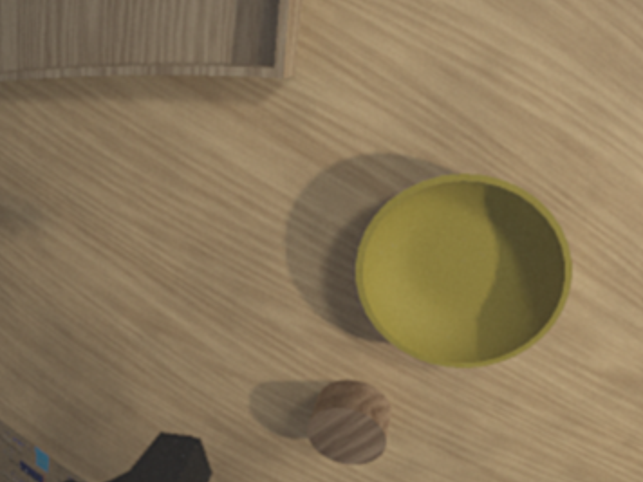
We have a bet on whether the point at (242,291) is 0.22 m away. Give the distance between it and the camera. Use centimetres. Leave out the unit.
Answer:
26.3
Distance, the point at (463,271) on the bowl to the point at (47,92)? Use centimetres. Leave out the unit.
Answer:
23.9
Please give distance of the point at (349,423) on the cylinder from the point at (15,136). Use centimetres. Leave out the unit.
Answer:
25.2
